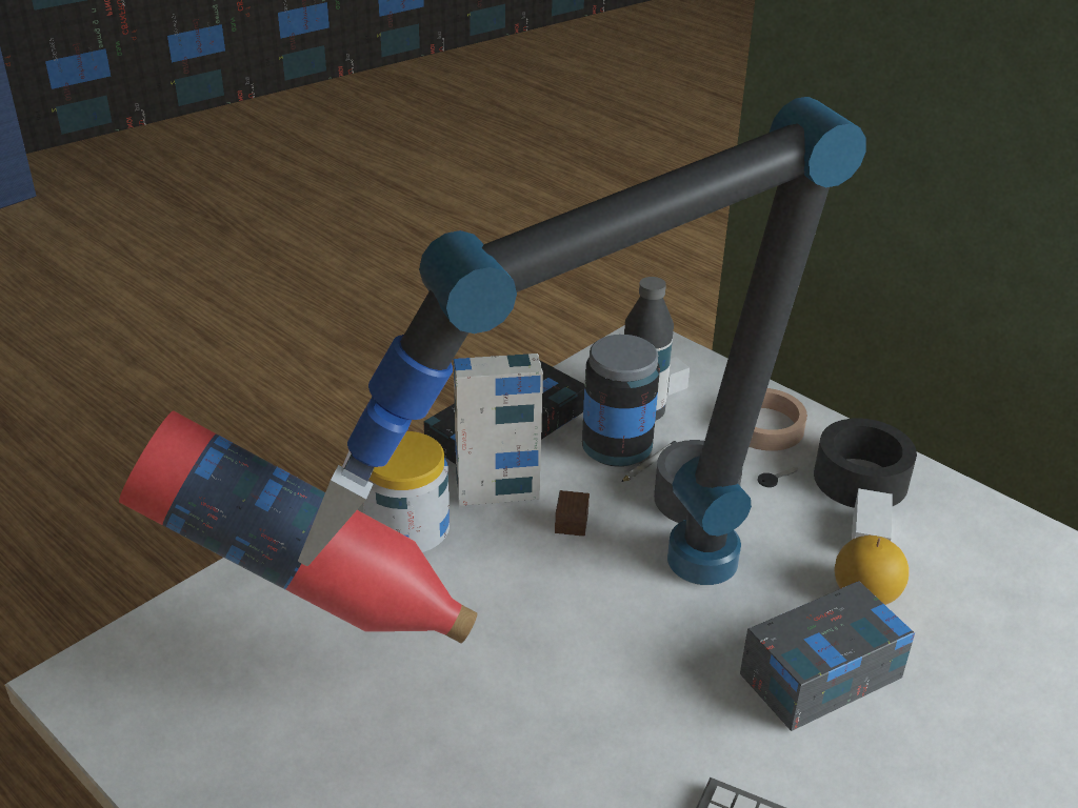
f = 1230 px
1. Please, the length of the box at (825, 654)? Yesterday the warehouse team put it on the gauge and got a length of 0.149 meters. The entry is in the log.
0.149 meters
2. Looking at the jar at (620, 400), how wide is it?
about 0.079 meters
